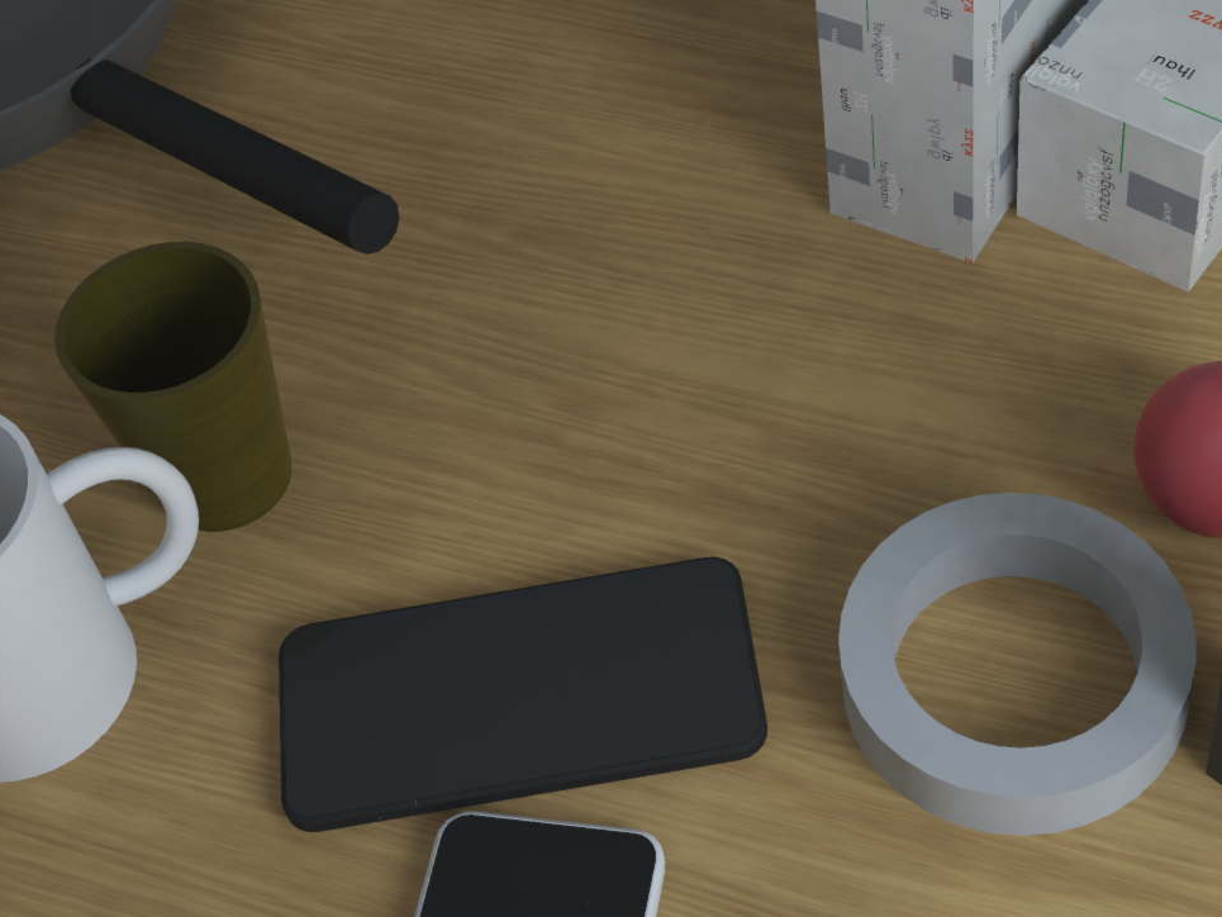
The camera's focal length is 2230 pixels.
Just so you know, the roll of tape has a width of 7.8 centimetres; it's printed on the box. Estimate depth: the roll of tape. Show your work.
Real size ≈ 7.8 cm (from the question)
Endpoints: (843, 678), (1196, 649)
Apparent size = sqrt((1196 - 843)^2 + (678 - 649)^2) = 354 px
Distance from the camera = focal length * real size / apparent size = 2230 * 7.8 / 354 = 49.1 cm
